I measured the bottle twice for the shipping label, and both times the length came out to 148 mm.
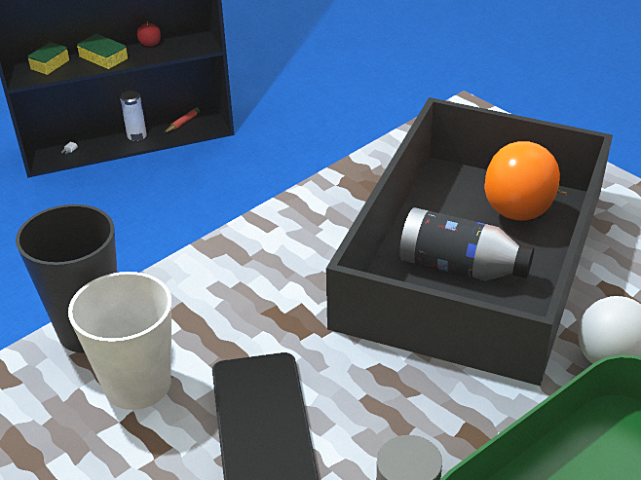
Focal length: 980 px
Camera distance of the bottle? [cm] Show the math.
True size = 14.8 cm (your figure)
Opposite edges: (402, 232), (531, 263)
Size in pixels = sqrt((531 - 402)**2 + (263 - 232)**2) = 133 px
Depth = focal length * true size / size in pixels = 980 * 14.8 / 133 = 109.1 cm
